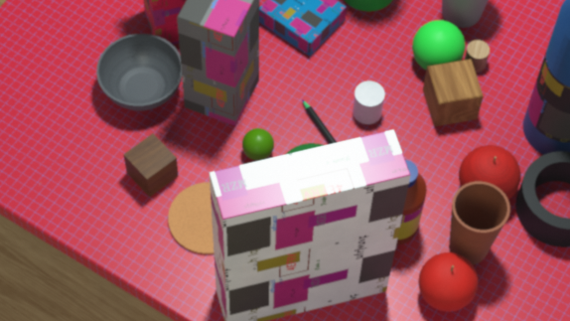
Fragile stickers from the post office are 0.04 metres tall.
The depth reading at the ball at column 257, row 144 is 1.65 metres.
